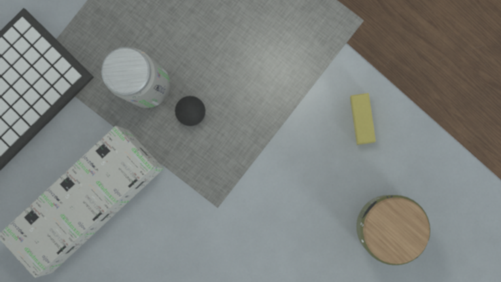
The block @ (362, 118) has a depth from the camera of 105.7 cm.
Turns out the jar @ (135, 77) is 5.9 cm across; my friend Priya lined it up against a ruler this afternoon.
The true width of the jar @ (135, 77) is 5.9 cm.
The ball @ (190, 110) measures 3.8 cm across.
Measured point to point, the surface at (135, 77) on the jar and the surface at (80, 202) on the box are 17.6 cm apart.
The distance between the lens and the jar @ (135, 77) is 95.1 cm.
